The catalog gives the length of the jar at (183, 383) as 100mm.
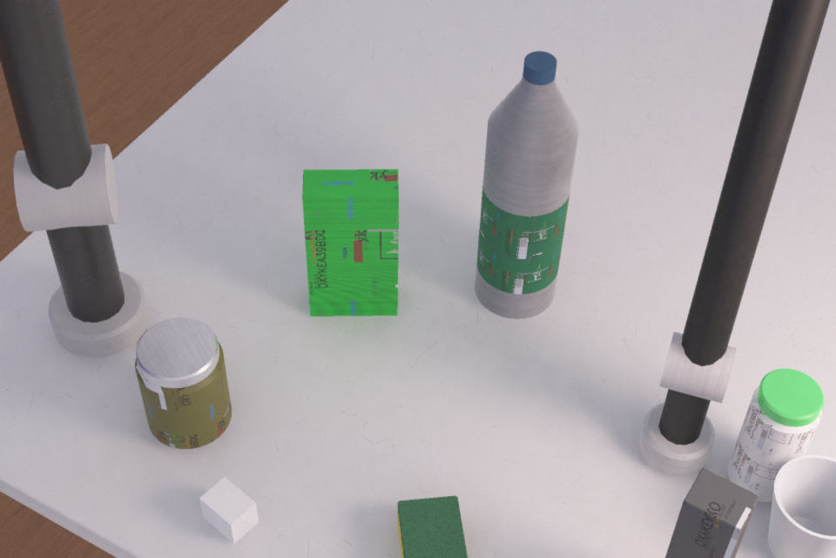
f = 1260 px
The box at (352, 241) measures 71mm across.
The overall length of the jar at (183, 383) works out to 100mm.
